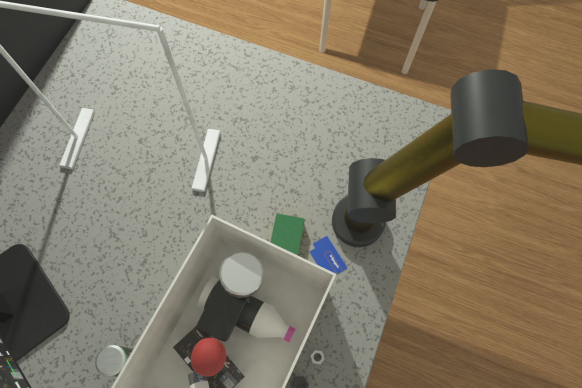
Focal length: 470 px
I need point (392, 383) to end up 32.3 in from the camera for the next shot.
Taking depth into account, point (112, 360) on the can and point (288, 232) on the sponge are 16.6 in apart.
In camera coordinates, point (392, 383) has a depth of 64.1 in.
